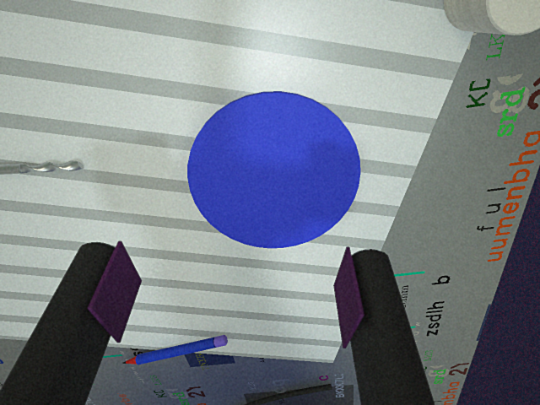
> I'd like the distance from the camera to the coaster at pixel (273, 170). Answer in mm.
The coaster at pixel (273, 170) is at a depth of 176 mm.
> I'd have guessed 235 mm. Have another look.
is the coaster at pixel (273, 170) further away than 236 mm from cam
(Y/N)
N.
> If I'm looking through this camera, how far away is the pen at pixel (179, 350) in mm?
In camera coordinates, the pen at pixel (179, 350) has a depth of 261 mm.
